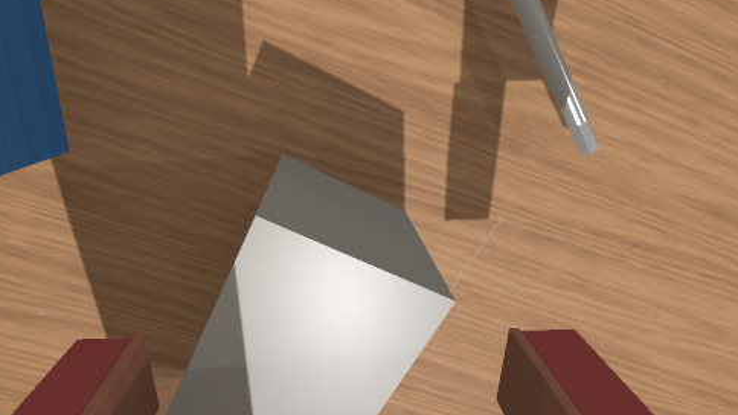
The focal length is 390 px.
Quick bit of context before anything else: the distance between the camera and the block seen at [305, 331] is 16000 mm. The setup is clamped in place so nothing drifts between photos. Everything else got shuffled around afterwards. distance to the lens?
That 16000 mm doesn't fit this picture. I'd estimate 83 mm.

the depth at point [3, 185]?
113 mm

